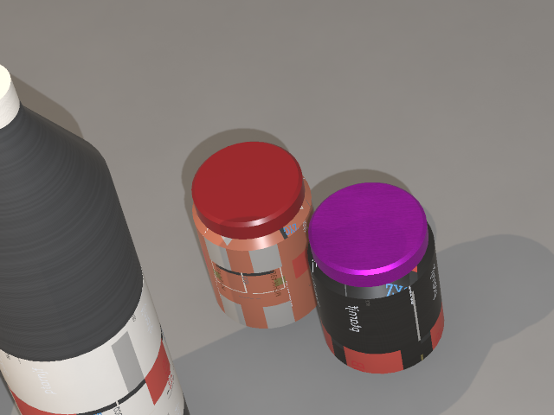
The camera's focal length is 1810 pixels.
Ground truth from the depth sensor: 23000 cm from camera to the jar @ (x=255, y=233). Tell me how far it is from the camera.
I think there's been a mix-up: it looks like 102 cm, not 23000 cm.

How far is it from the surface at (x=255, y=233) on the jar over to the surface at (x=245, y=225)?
0.9 cm

